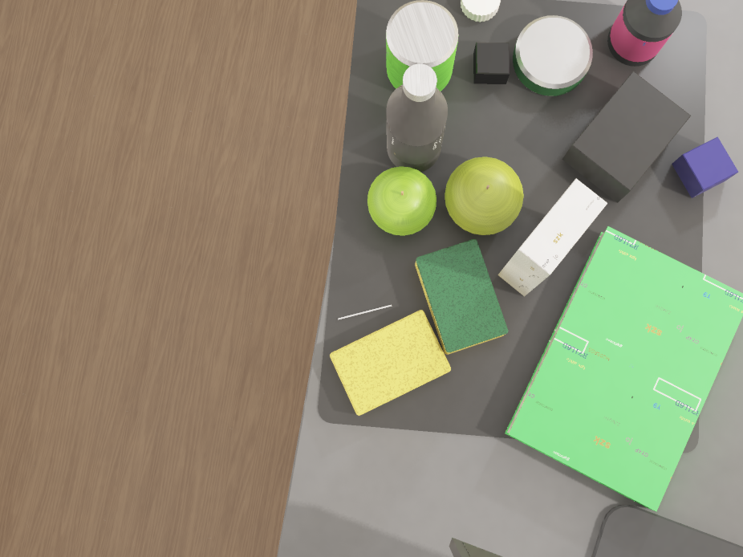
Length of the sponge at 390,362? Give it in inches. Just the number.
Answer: 4.2
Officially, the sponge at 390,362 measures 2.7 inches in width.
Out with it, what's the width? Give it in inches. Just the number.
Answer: 2.7
